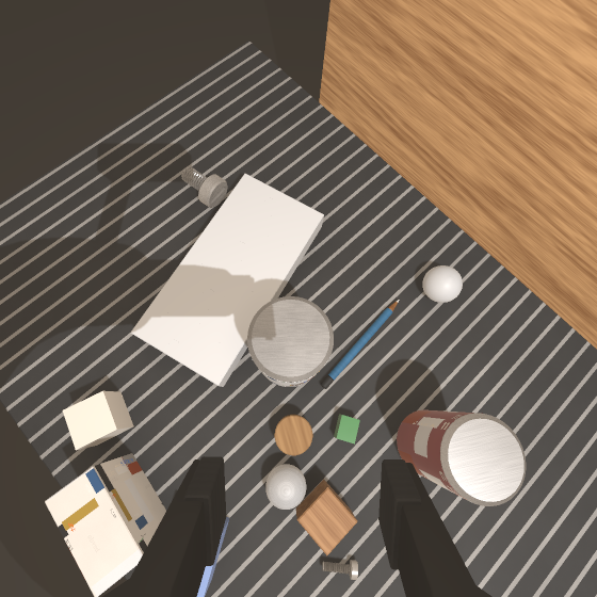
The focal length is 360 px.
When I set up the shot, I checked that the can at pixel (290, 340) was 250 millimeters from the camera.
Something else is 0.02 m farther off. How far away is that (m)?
0.27 m.
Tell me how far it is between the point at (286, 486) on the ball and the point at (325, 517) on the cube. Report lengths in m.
0.037 m.
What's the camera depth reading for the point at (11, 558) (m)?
0.773 m.
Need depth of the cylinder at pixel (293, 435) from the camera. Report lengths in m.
0.296 m.
